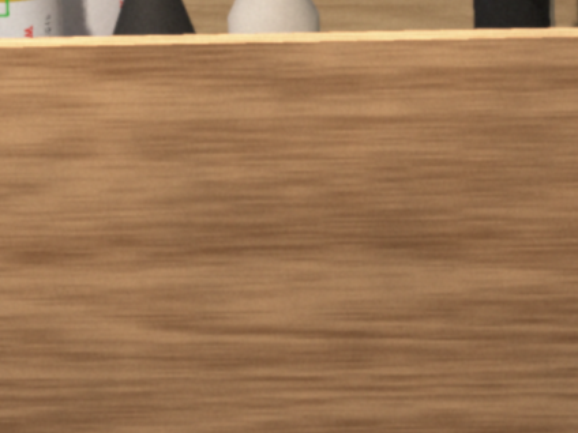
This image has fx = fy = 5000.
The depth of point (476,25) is 2.99 m.
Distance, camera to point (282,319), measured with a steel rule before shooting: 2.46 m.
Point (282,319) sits 2.46 m from the camera.
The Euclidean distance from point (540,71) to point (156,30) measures 0.49 m.
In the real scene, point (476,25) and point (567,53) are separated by 0.59 m, point to point.
